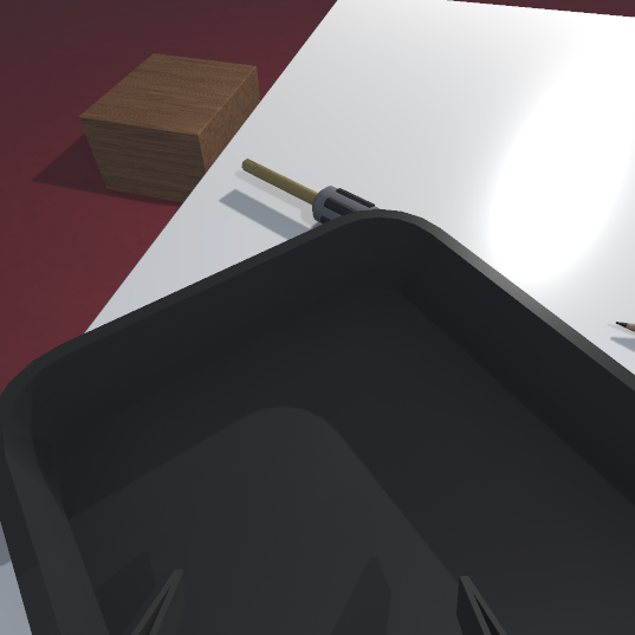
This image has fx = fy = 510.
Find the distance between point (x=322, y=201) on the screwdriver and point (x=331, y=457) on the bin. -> The distance is about 6.1 inches.
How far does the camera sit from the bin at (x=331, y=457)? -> Its depth is about 8.6 inches.
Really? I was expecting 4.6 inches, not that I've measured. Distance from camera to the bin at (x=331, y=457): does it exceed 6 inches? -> Yep
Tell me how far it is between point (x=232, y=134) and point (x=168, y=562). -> About 73.1 inches, straight-line.
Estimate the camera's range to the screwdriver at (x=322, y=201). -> Close to 11.9 inches.
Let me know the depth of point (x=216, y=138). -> It's 69.1 inches away.
